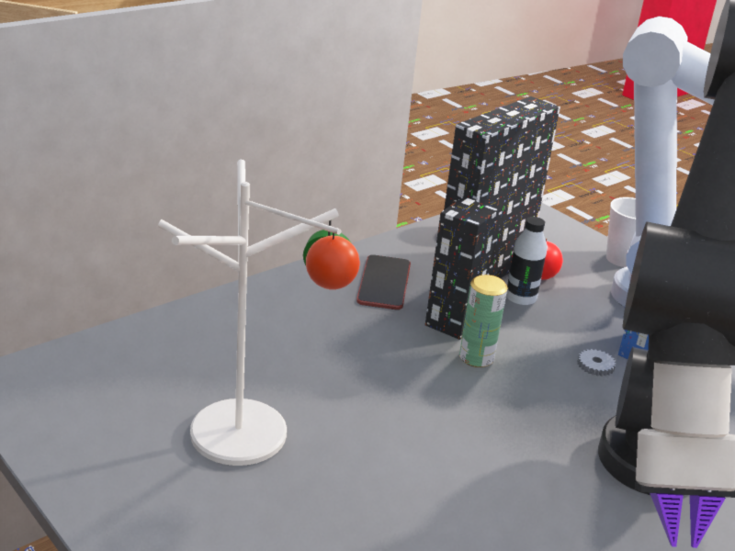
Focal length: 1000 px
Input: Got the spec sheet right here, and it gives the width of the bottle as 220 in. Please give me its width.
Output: About 2 in, going by the photo. Is 220 in a typo?
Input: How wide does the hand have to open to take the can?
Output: Approximately 2 in.
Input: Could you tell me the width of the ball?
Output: Approximately 2.2 in.
